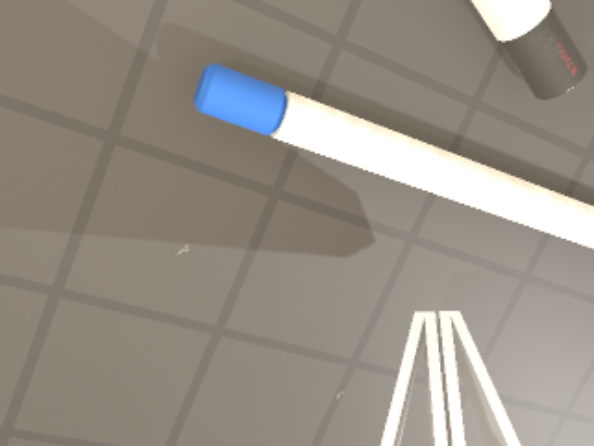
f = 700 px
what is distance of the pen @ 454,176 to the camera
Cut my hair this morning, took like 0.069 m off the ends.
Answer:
approx. 0.119 m
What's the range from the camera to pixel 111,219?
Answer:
approx. 0.119 m
